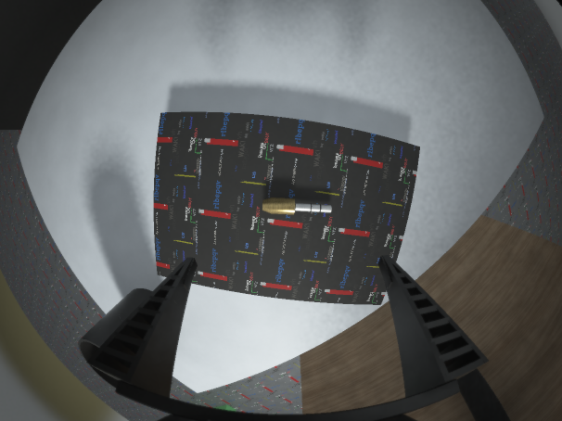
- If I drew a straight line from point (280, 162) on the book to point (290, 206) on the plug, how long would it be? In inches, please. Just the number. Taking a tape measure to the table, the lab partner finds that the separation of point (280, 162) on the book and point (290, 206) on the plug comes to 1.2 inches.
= 1.2
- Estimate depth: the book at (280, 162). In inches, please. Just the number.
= 5.7
